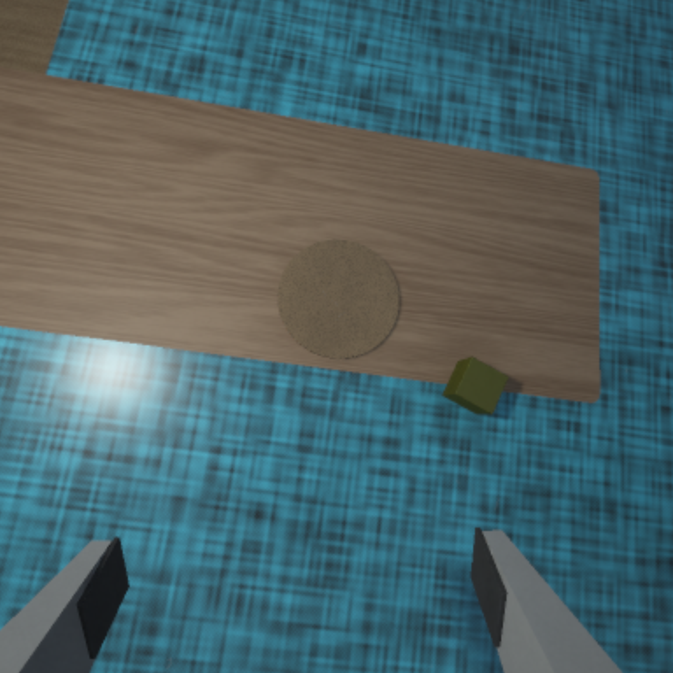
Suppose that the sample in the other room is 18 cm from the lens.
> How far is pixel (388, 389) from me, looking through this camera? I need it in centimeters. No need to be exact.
38 cm
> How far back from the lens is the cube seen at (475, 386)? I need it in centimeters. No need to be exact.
35 cm
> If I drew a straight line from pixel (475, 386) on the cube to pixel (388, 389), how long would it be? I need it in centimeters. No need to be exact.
7 cm
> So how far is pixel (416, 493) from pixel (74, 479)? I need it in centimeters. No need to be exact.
25 cm
